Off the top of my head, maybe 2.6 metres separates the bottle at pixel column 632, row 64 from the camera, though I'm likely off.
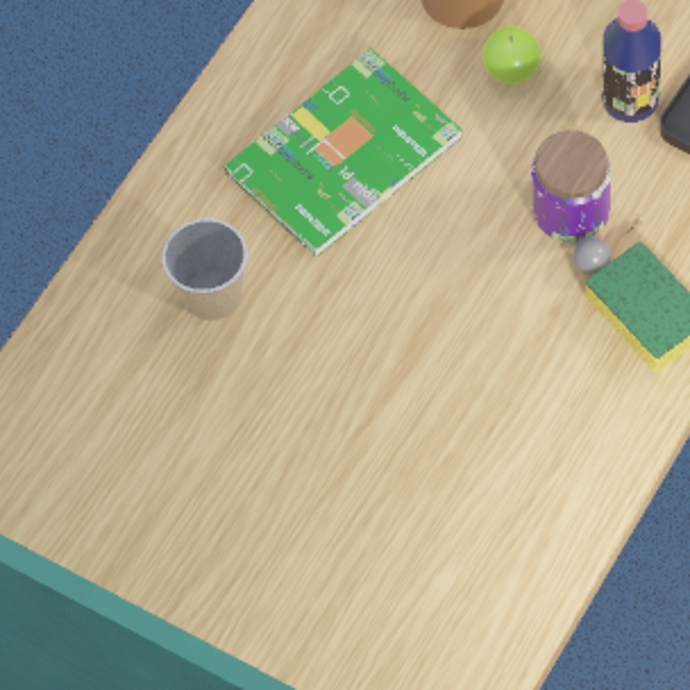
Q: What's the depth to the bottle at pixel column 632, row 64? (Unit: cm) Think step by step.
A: Actual span ≈ 5.8 cm
Opposite edges: (602, 61), (659, 61)
Apparent span = 659 - 602 = 57 px
Focal length ≈ 3320 px
Depth = focal length × actual span / apparent span = 3320 × 5.8 / 57 = 337.8 cm
